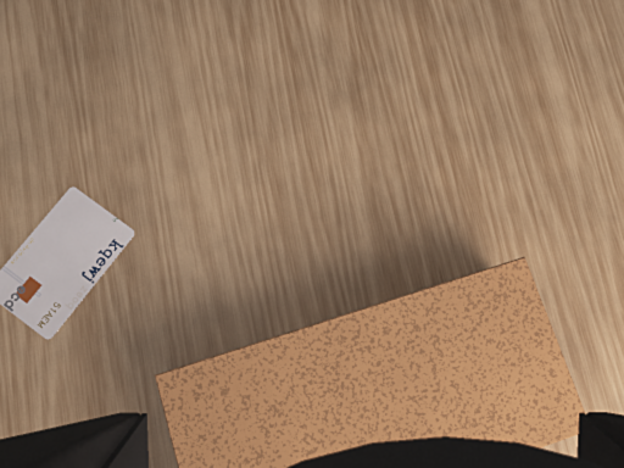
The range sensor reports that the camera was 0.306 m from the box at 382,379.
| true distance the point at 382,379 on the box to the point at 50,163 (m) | 0.271 |
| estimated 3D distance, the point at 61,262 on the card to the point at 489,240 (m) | 0.298 |
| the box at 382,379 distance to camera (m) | 0.306 |
